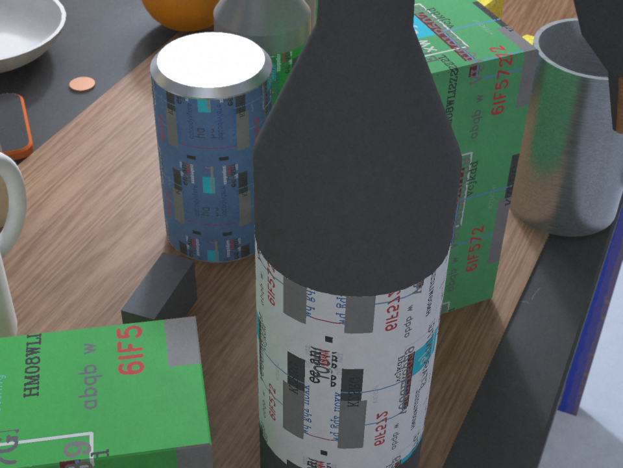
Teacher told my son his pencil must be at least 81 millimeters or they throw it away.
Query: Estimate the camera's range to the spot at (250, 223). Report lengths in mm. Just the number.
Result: 573
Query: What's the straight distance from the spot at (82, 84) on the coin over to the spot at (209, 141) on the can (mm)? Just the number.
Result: 249
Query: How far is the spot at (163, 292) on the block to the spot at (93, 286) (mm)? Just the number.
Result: 65
